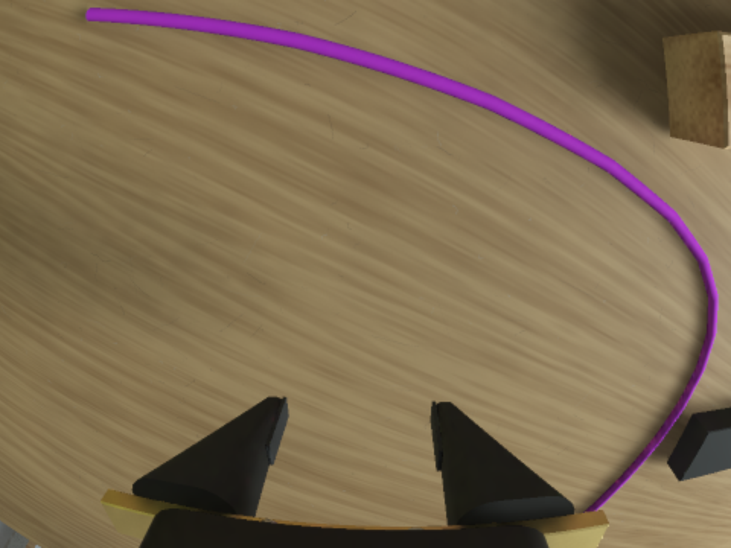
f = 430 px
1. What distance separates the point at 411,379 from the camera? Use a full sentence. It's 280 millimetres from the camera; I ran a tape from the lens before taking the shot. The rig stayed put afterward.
The point at 411,379 is at a depth of 280 millimetres.
